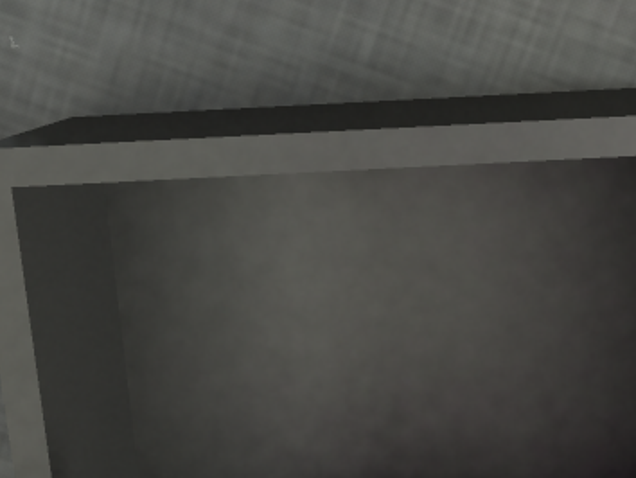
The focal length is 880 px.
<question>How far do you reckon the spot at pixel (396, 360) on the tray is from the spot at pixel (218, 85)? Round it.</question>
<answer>Around 0.07 m, point to point.</answer>
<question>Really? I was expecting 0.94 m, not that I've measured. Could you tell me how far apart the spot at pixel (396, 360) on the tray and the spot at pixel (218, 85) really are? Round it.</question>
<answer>Approximately 0.07 m.</answer>
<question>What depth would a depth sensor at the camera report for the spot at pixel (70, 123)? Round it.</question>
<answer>Approximately 0.18 m.</answer>
